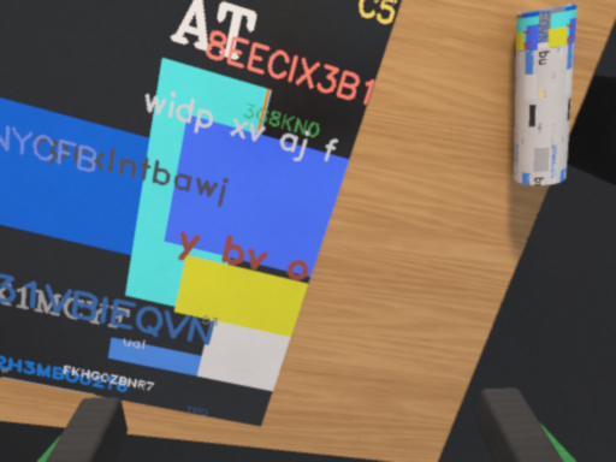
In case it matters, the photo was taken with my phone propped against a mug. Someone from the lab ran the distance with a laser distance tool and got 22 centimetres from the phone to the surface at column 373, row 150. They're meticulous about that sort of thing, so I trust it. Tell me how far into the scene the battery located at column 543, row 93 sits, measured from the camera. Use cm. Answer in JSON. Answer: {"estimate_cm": 19.1}
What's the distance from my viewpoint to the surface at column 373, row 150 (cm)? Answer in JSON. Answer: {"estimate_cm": 22}
